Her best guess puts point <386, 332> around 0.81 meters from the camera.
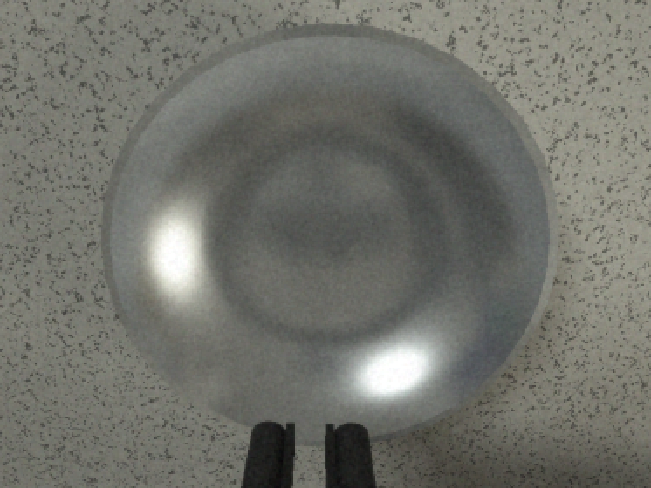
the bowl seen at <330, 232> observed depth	0.174 meters
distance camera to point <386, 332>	0.186 meters
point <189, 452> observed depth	0.219 meters
